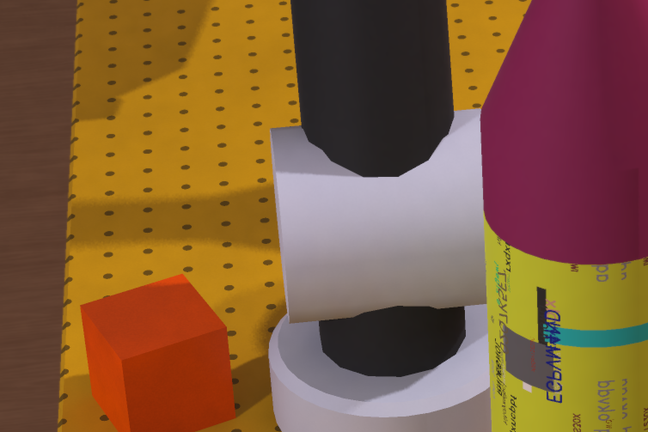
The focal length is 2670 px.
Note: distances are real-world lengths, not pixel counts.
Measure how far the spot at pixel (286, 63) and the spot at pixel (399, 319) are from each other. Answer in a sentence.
I get 33.3 cm.
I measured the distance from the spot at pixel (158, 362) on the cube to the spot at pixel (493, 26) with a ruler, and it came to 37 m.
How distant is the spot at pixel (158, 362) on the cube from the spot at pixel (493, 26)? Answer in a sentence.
About 36.9 cm, going by the photo. Is 37 m a typo?
